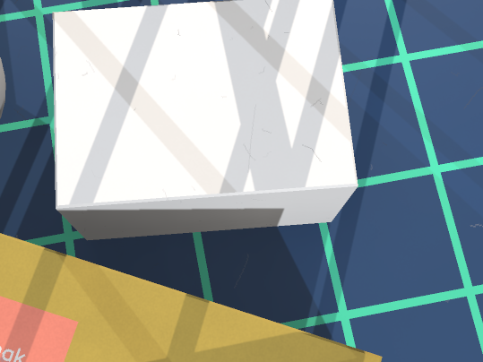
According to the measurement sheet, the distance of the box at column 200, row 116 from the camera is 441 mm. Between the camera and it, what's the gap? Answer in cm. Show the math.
Depth ≈ 44.1 cm (given)
So the depth is 44.1 cm.
